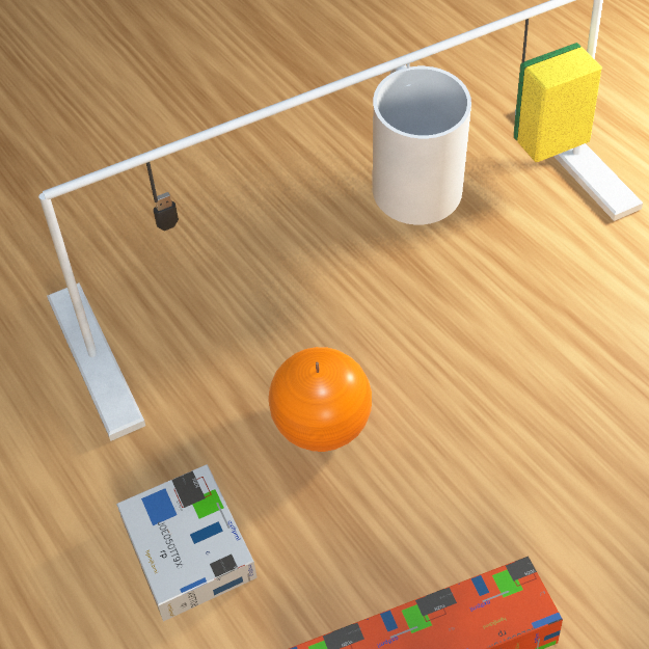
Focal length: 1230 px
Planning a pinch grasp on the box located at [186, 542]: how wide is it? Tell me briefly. Around 7.2 cm across.
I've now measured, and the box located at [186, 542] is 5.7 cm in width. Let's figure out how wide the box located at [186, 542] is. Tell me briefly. 5.7 cm wide.
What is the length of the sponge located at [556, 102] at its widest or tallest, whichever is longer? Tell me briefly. 7.5 cm end to end.
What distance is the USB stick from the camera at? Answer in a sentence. The depth is 74.5 cm.
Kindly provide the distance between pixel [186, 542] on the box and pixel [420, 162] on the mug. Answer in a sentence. It comes to 25.9 cm.
